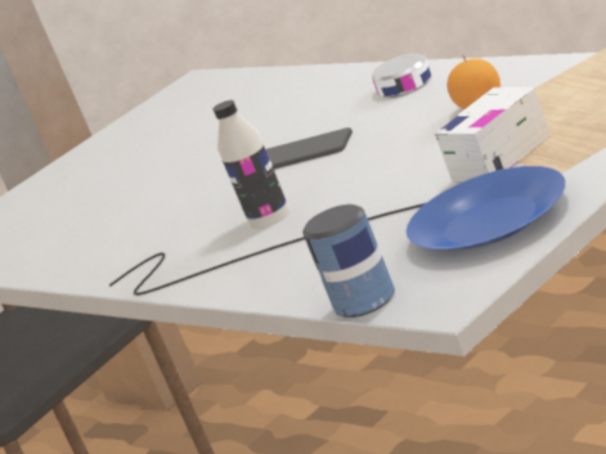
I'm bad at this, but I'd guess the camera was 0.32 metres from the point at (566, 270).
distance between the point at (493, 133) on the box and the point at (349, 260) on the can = 0.33 metres
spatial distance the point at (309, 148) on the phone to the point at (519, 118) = 0.4 metres
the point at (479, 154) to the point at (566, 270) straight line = 1.79 metres
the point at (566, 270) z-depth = 4.01 metres
